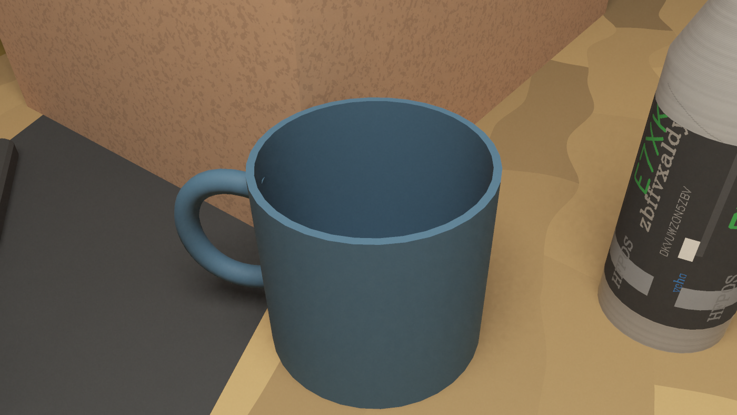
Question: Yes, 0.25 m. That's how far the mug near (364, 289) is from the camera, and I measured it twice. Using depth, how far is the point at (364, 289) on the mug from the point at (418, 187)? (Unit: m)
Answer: 0.107

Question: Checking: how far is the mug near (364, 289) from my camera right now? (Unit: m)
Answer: 0.25

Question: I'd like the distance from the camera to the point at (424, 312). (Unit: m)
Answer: 0.263

